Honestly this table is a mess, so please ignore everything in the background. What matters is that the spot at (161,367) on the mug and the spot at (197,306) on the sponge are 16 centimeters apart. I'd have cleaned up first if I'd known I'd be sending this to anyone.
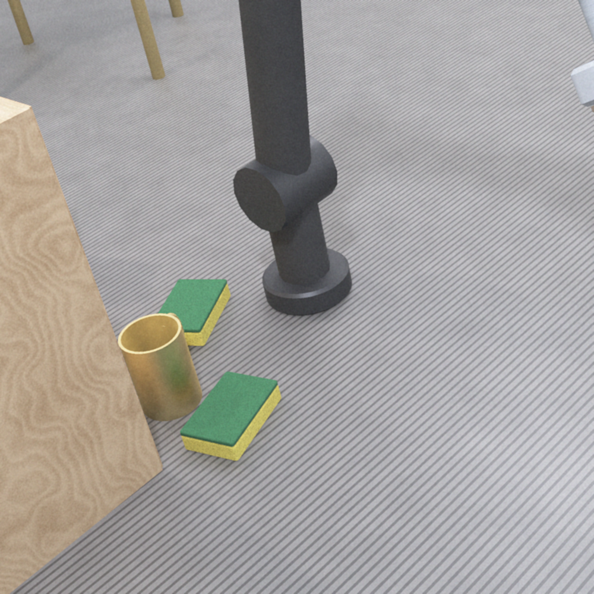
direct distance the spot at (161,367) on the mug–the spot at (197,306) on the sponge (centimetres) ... 16
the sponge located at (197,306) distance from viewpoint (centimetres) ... 109.3
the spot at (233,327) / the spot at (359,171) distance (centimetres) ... 34.6
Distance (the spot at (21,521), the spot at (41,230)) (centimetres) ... 24.8
